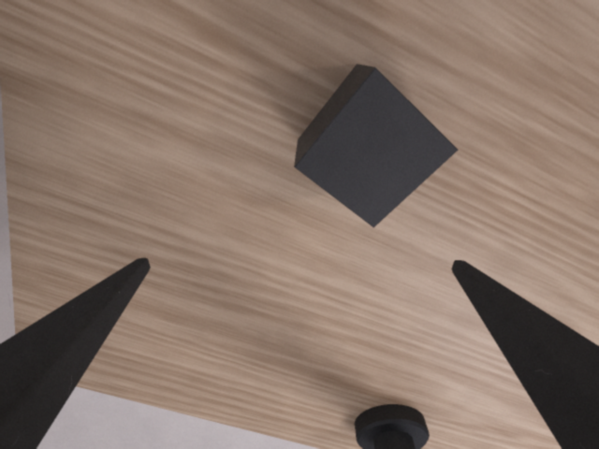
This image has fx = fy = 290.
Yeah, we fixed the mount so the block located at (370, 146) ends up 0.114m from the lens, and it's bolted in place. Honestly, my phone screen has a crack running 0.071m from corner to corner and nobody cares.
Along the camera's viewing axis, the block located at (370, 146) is 0.114m out.
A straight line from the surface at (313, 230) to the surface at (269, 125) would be 0.069m long.
